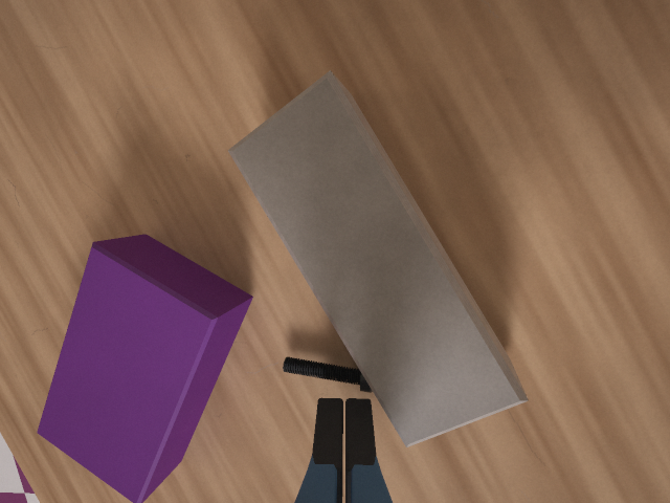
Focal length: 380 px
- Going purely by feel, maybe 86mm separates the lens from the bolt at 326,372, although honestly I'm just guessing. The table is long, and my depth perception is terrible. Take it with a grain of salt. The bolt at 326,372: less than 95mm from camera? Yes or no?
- no
